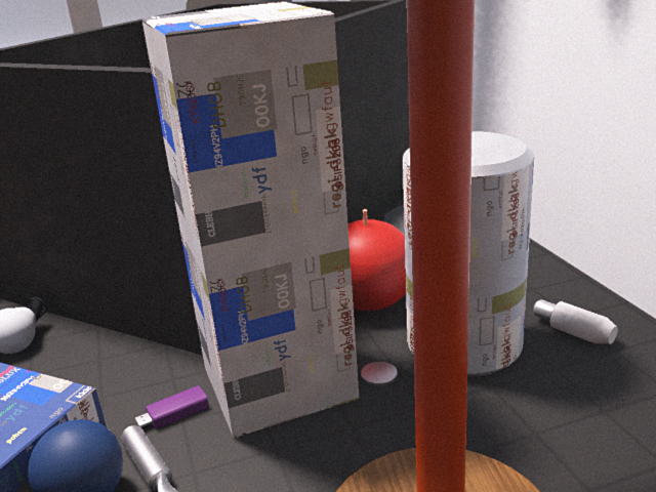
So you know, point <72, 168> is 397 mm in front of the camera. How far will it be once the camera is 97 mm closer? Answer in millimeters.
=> 300 mm.
